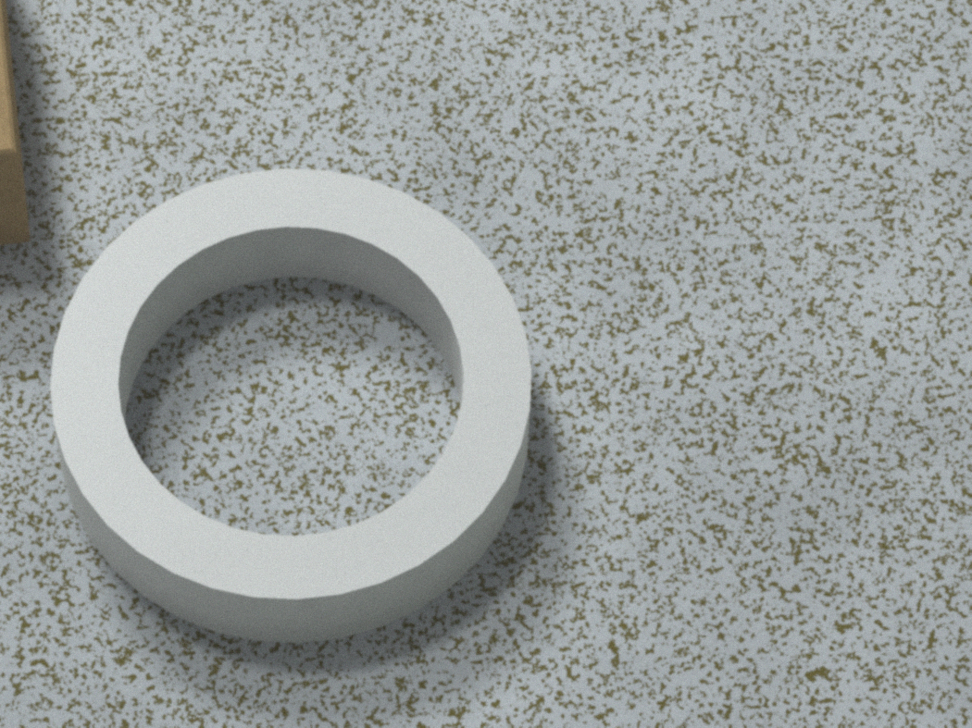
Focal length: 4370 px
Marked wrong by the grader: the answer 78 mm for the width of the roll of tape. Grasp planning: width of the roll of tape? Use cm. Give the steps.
Distance ≈ 95.9 cm
Endpoints: (55, 431), (530, 379)
Span in the image = √((530 − 55)² + (431 − 379)²) = 478 px
True span = distance × span in the image / focal length = 95.9 × 478 / 4370 = 10.5 cm
